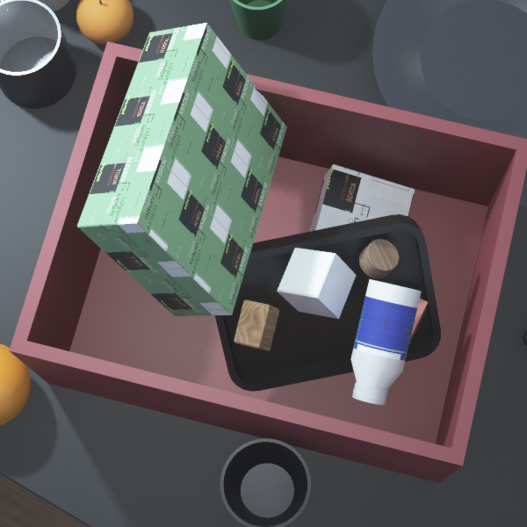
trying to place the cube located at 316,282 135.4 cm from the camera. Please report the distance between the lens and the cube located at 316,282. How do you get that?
Physical span: about 6.1 cm
Endpoints: (286, 270), (348, 294)
Span in pixels = sqrt((348 - 286)^2 + (294 - 270)^2) = 66 px
Focal length: about 1210 px
Depth = focal length * physical span / span in pixels = 1210 * 6.1 / 66 = 111.8 cm
